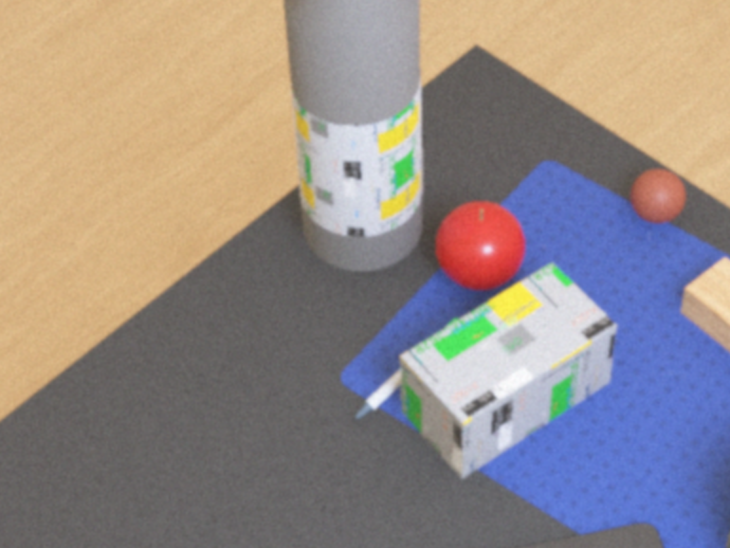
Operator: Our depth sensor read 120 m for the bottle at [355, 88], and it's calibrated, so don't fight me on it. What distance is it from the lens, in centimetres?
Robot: About 120 cm, going by the photo. Is 120 m a typo?
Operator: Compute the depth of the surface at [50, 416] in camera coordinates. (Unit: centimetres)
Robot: roughly 128 cm
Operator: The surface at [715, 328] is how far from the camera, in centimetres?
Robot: roughly 130 cm
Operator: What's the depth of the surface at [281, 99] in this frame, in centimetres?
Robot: roughly 259 cm
